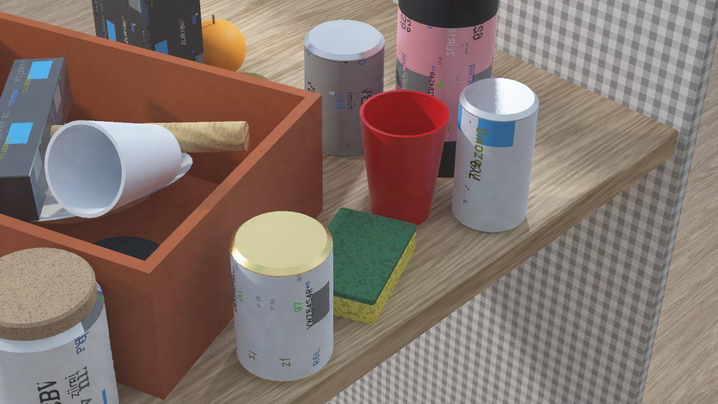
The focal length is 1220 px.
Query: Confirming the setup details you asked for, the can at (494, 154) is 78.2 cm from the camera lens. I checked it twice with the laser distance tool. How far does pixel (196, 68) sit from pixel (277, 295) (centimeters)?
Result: 21.4
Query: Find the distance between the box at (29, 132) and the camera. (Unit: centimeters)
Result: 75.6
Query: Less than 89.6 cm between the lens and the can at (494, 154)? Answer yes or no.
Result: Yes
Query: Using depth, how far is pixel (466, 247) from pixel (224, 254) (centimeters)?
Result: 17.8
